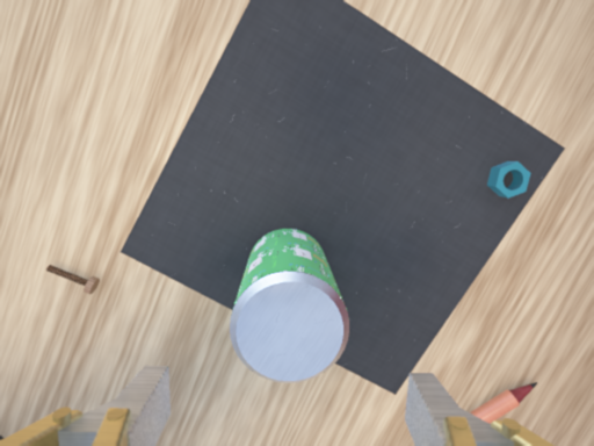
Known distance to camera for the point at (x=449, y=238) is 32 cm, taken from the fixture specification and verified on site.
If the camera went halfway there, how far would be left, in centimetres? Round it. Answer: 16 cm
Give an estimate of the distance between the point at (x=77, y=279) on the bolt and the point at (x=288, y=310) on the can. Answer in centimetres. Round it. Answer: roughly 21 cm
